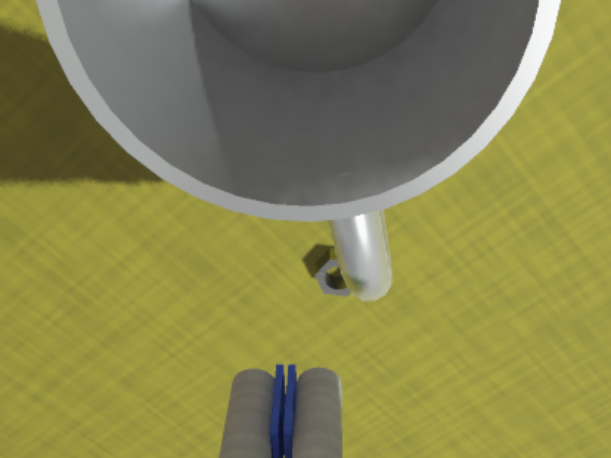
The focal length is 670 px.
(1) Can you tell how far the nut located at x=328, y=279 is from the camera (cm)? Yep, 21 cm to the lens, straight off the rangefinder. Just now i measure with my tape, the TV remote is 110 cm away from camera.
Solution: That's given as 21 cm.
